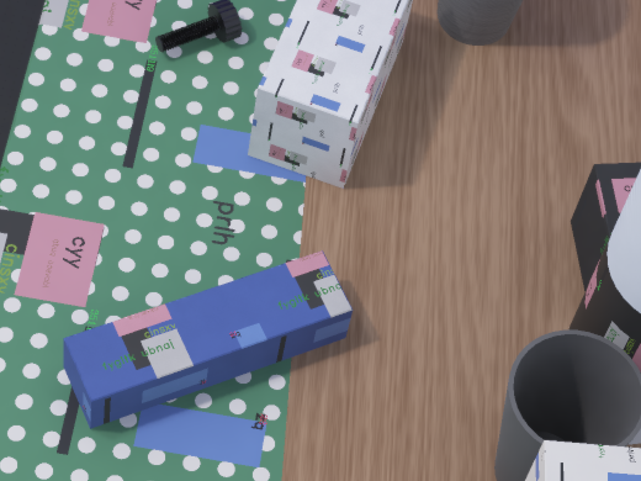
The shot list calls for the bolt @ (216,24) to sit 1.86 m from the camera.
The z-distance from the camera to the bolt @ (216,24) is 1.42 m.
